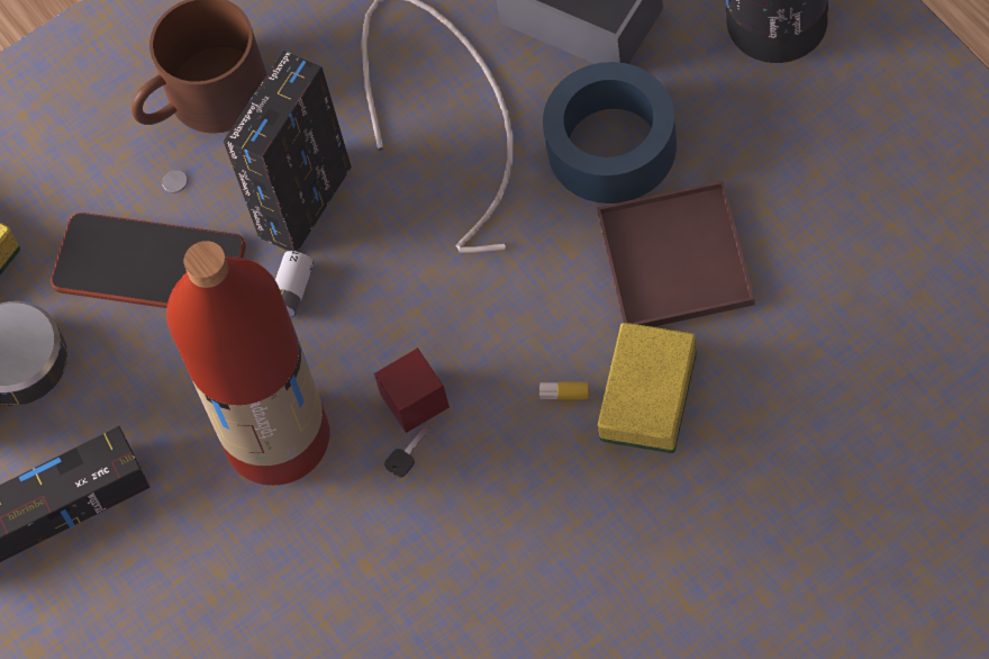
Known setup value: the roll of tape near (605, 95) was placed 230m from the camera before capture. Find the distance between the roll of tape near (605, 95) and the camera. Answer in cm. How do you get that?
230m can't be right, so I'll go by the picture.
True size ≈ 10.8 cm
Endpoints: (546, 143), (674, 122)
Size in pixels = √((674 − 546)² + (143 − 122)²) = 130 px
Focal length ≈ 2800 px
Depth = focal length × true size / size in pixels = 2800 × 10.8 / 130 = 232.6 cm
